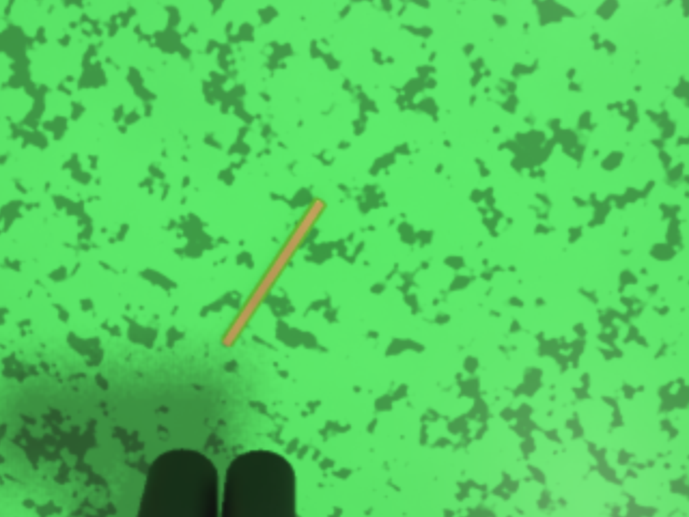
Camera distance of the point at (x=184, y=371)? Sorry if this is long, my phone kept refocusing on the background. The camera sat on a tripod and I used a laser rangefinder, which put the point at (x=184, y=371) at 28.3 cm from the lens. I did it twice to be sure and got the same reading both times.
The answer is 28.3 cm.
